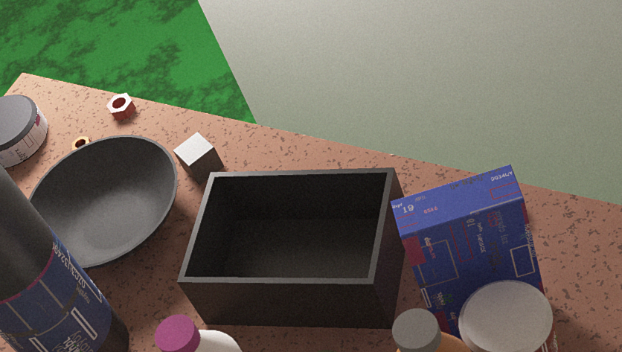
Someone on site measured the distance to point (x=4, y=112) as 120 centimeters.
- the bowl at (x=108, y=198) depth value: 111.6 centimeters
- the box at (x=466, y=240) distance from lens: 78.2 centimeters
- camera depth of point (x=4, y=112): 120 centimeters
